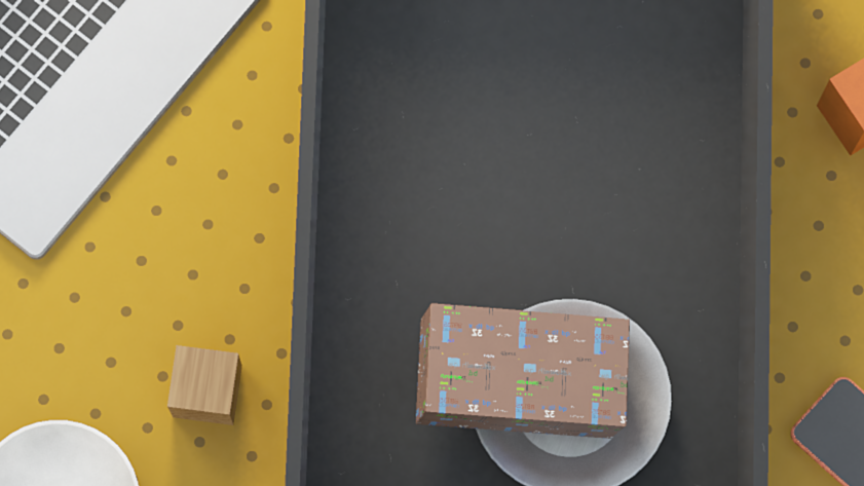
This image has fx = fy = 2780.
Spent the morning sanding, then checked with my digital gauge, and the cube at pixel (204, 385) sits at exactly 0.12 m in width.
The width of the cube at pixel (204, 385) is 0.12 m.
